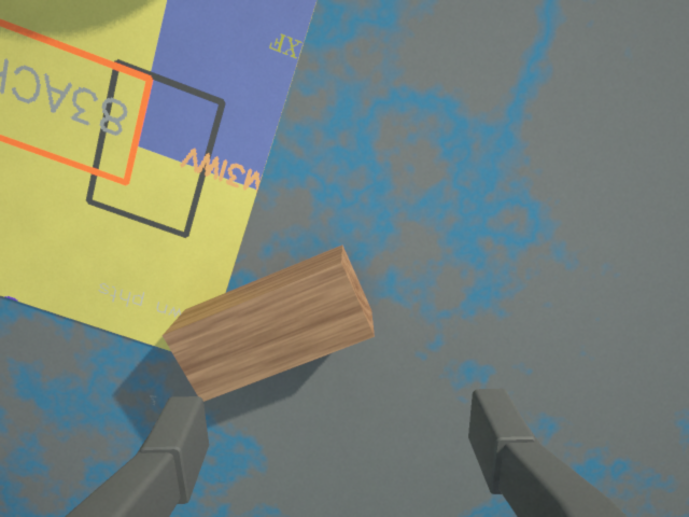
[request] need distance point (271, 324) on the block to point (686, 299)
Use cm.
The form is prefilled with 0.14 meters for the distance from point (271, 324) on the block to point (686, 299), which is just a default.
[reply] 20 cm
